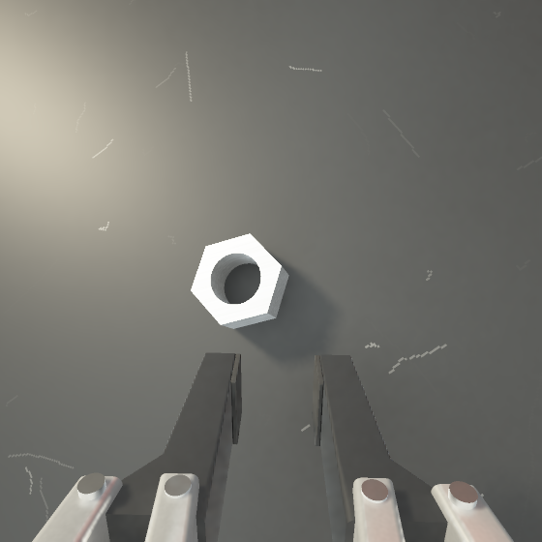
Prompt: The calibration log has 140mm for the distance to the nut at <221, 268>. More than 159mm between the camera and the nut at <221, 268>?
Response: nope

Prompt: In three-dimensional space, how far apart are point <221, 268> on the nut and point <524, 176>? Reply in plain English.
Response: It comes to 102mm.

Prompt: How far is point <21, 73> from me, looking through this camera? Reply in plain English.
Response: The camera is 191mm from point <21, 73>.

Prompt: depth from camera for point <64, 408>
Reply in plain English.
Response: Depth: 150mm.

